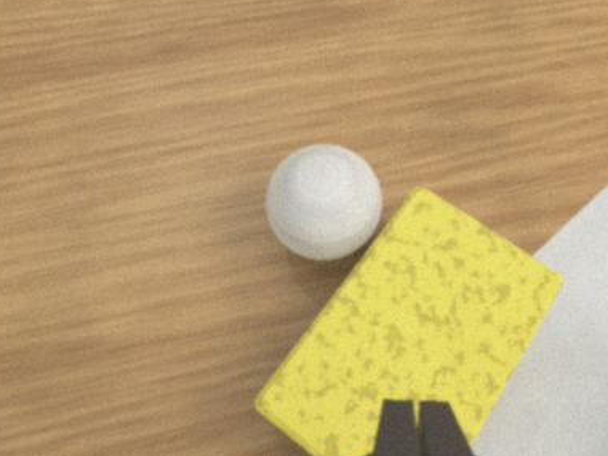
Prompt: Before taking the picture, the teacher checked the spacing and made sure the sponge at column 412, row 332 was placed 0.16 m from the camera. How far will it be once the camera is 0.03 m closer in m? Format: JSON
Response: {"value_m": 0.13}

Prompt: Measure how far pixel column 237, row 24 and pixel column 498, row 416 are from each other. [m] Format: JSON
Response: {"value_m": 0.187}

